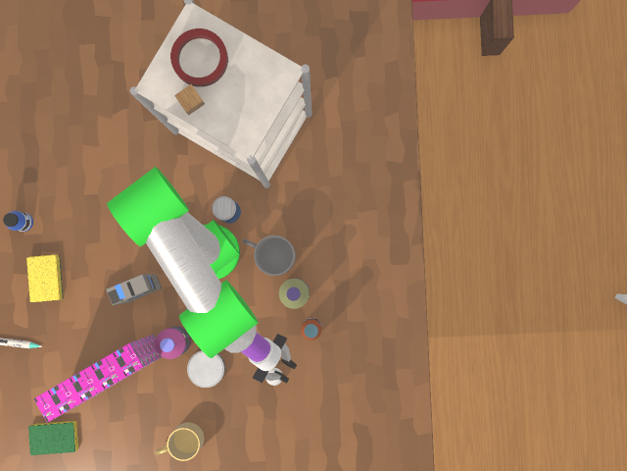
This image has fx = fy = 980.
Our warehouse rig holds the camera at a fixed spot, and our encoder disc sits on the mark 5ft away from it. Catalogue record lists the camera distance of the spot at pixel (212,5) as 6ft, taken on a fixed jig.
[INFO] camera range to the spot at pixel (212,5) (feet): 6
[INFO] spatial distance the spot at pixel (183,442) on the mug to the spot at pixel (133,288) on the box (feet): 1
